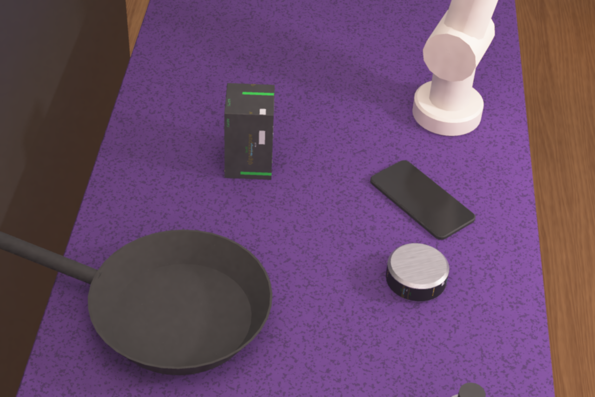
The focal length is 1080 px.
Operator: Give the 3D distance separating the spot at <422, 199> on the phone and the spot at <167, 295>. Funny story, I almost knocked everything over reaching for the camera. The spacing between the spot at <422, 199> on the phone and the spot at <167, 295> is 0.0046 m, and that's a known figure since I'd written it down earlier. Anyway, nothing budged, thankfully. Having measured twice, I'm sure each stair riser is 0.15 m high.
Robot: About 0.41 m, going by the photo. Is 0.0046 m a typo?
